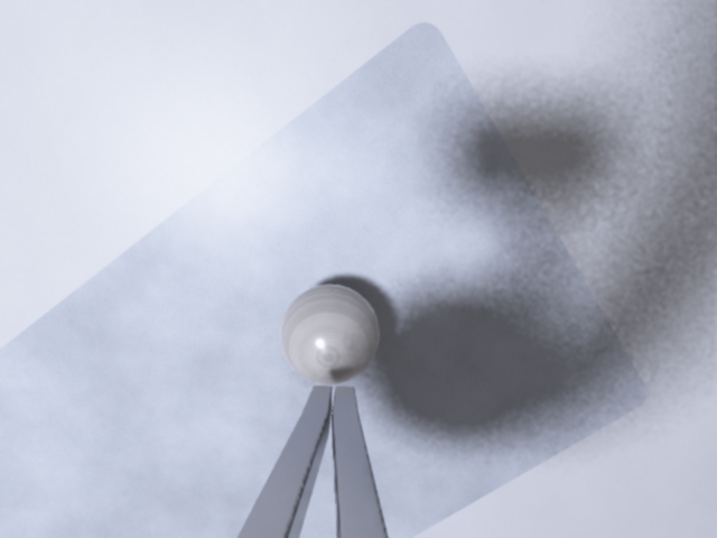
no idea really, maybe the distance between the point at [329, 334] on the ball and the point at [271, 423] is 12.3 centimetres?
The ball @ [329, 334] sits 15.9 centimetres from the camera.
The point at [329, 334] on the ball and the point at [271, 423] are 9.4 centimetres apart.
